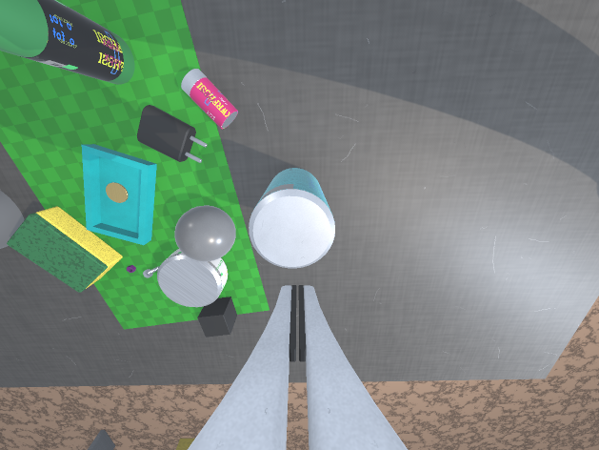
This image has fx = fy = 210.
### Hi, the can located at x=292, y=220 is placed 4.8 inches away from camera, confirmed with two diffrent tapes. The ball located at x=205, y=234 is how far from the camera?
approx. 6.9 inches

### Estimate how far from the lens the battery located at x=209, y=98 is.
approx. 6.5 inches

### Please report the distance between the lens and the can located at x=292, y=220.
4.8 inches

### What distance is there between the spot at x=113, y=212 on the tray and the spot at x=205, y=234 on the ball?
approx. 4.8 inches

